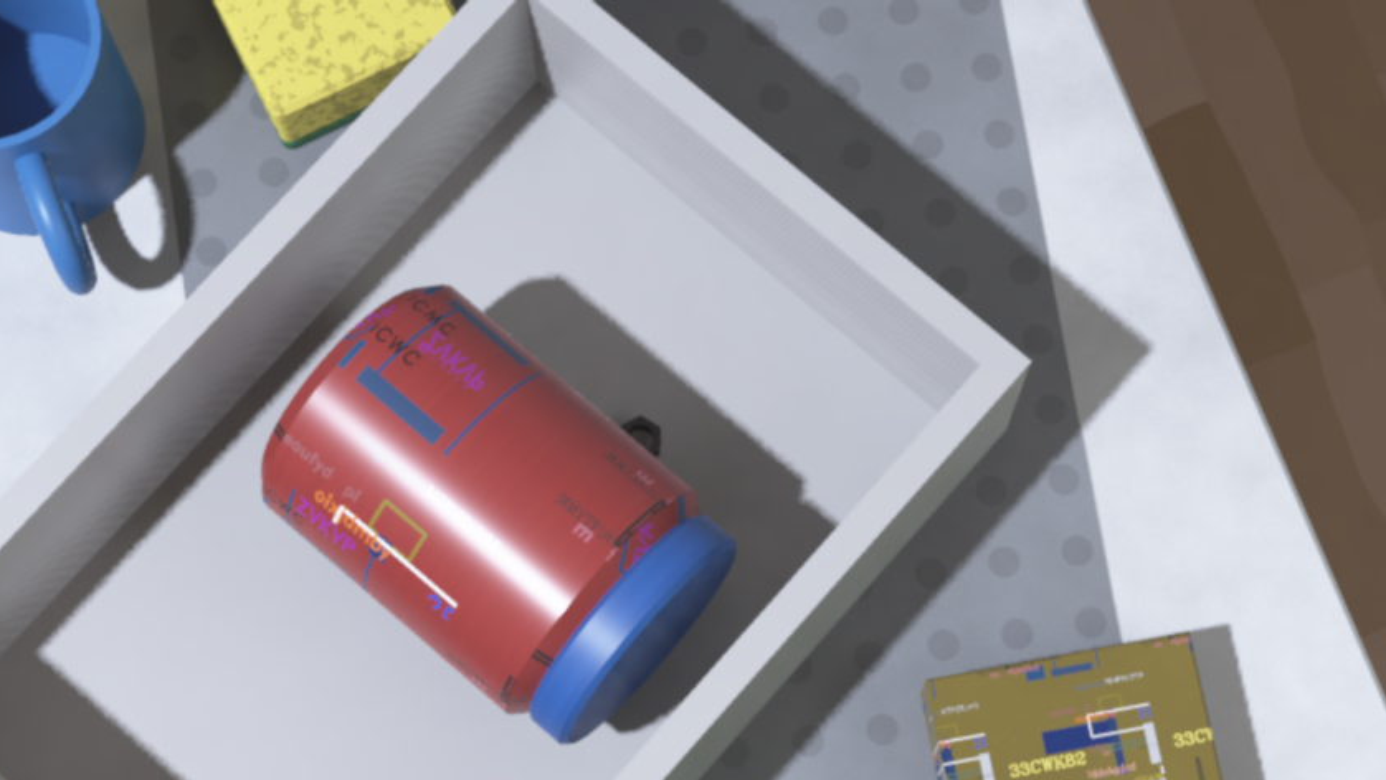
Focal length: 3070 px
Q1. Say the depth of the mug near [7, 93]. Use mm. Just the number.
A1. 995

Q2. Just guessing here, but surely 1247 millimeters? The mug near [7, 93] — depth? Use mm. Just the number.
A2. 995

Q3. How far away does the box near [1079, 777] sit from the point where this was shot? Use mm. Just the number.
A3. 927

